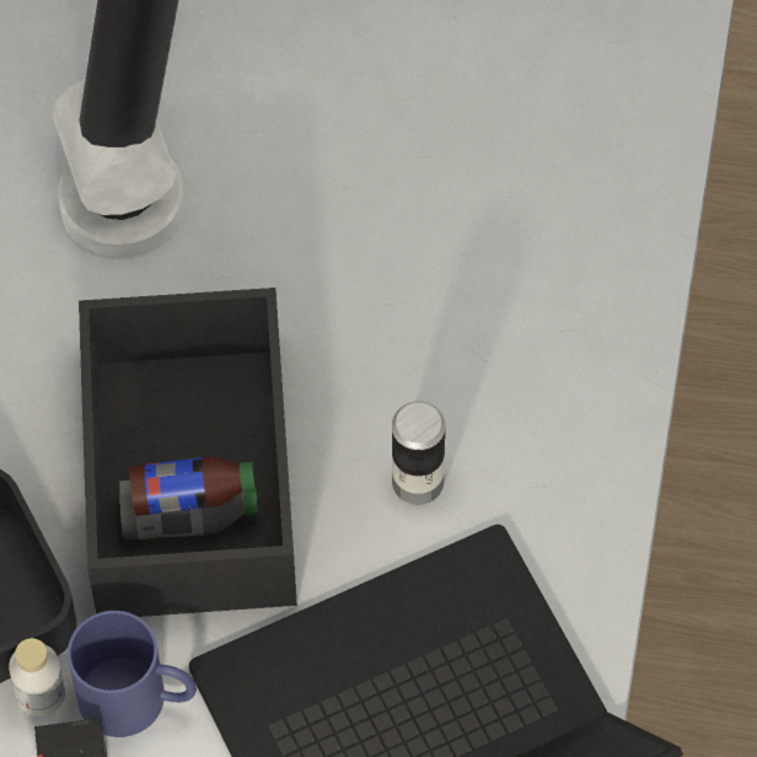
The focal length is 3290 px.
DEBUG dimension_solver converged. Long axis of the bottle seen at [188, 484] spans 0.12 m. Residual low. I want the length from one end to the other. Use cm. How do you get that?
True size = 12.0 cm (given)
There's nothing to calculate: the length is 12.0 cm.
